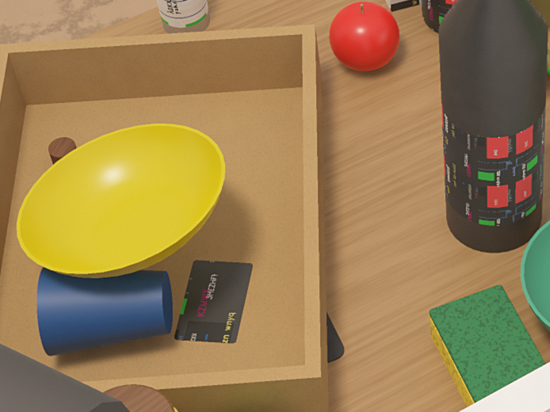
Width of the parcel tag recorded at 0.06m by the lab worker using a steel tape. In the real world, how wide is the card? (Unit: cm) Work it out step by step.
Depth ≈ 133.3 cm
Endpoints: (185, 295), (243, 308)
Size in the image = √((243 - 185)² + (308 - 295)²) = 59 px
Focal length ≈ 1530 px
Actual size = depth × size in the image / focal length = 133.3 × 59 / 1530 = 5.1 cm
